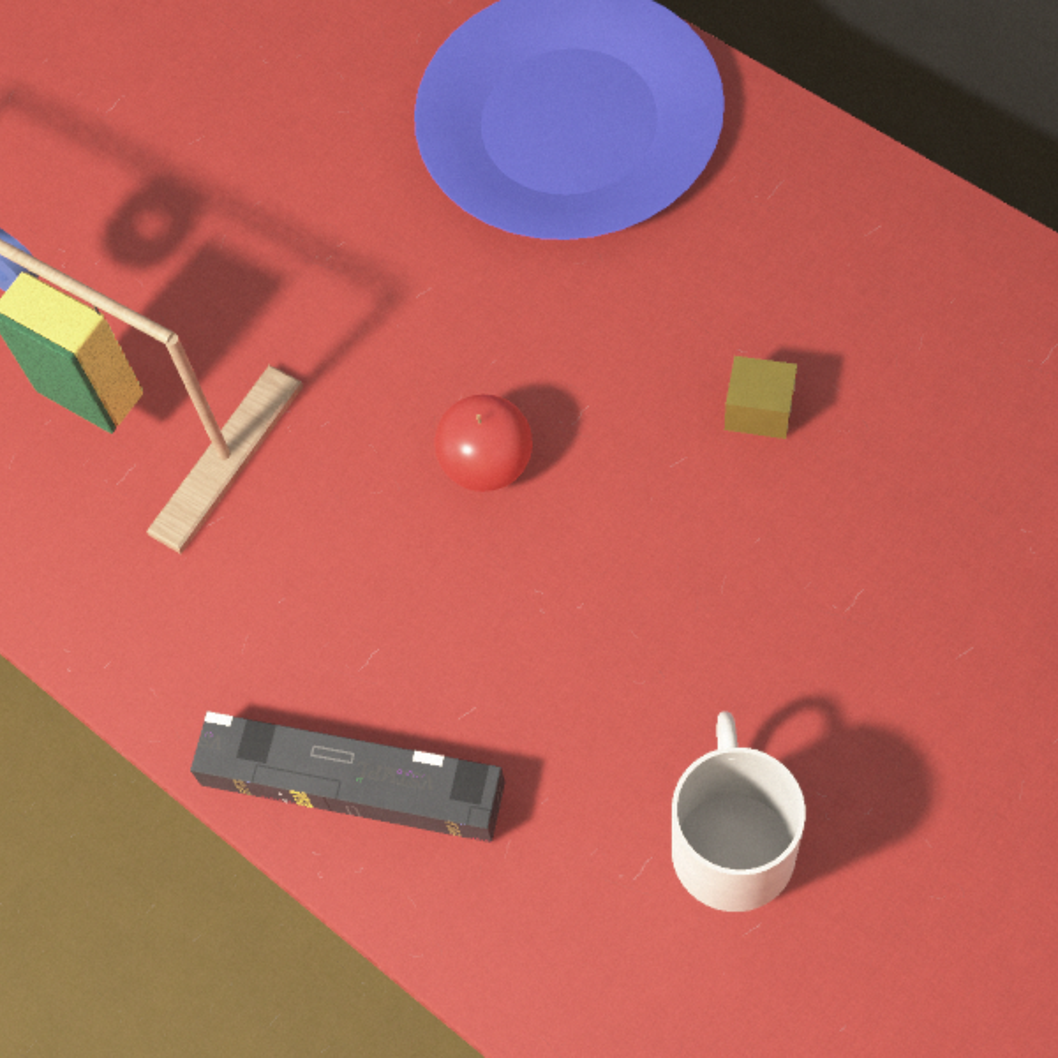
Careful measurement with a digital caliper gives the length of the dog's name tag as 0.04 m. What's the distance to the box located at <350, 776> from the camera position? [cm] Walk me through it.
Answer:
Actual size ~ 21.0 cm
Endpoints: (198, 747), (499, 805)
Size in pixels = sqrt((499 - 198)**2 + (805 - 747)**2) = 307 px
Focal length ~ 1960 px
Depth = focal length * actual size / size in pixels = 1960 * 21.0 / 307 = 134.1 cm
